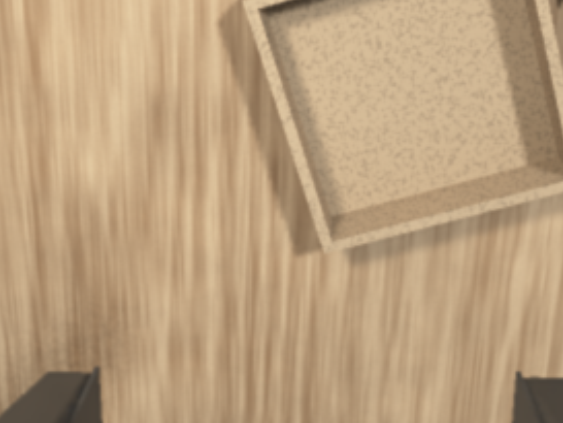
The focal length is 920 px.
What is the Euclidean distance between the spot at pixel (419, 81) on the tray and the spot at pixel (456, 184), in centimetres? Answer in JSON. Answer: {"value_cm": 5.1}
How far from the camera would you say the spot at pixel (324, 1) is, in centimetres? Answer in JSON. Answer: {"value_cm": 37.8}
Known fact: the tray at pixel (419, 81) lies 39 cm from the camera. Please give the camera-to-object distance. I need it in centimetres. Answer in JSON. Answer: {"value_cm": 39}
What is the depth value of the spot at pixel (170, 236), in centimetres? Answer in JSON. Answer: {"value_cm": 42.9}
